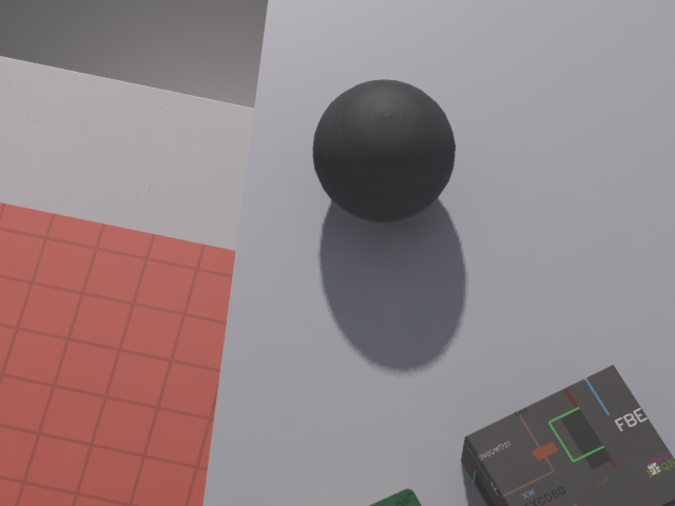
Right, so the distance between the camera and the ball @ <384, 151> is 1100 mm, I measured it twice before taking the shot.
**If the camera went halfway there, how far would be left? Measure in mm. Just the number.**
550

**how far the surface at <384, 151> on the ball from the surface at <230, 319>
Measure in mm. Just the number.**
113

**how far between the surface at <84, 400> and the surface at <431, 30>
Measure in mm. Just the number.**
367

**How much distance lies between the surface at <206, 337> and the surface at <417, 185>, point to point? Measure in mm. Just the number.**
379

